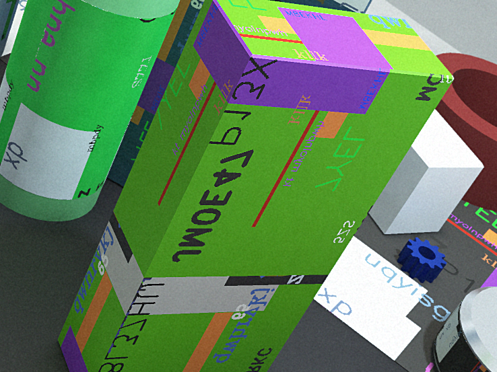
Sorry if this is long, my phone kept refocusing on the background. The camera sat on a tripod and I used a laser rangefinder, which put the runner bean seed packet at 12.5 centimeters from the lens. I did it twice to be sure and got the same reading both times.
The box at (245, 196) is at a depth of 38.2 centimeters.
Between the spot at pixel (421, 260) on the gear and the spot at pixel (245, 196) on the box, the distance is 24.2 centimeters.
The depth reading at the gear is 59.4 centimeters.
